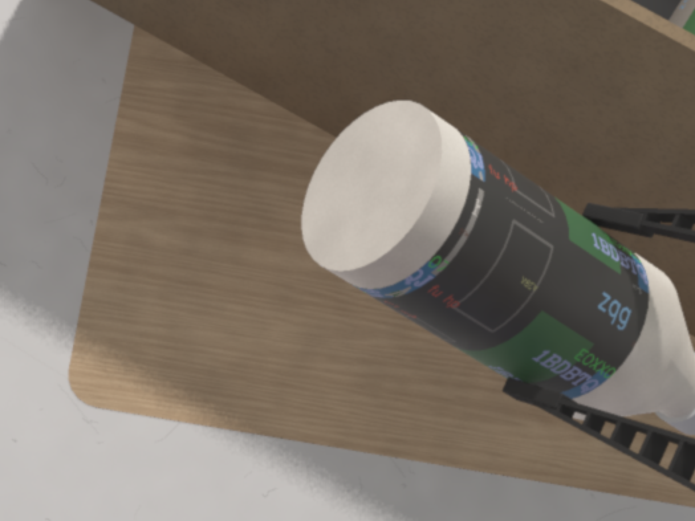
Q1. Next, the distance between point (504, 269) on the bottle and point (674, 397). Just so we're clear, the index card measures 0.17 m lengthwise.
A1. 0.119 m

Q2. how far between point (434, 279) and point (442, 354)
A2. 0.284 m

